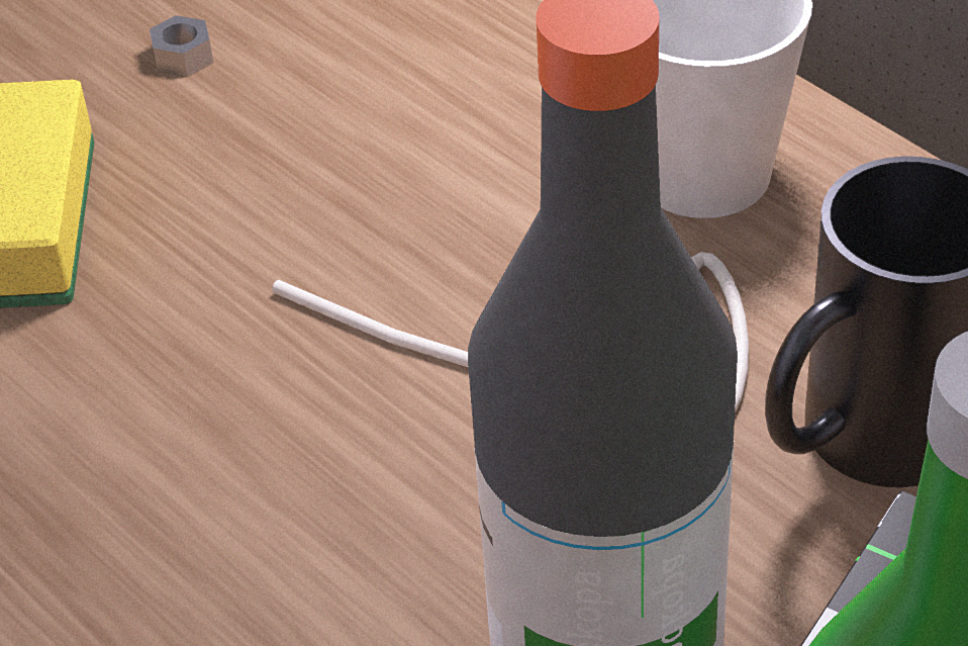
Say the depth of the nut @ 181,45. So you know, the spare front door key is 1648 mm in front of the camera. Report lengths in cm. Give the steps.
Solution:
Physical size: about 2.5 cm
Edge pixels: (153, 51), (209, 40)
Apparent size = sqrt((209 - 153)^2 + (51 - 40)^2) = 57 px
Focal length: about 2160 px
Depth = focal length * physical size / apparent size = 2160 * 2.5 / 57 = 94.7 cm
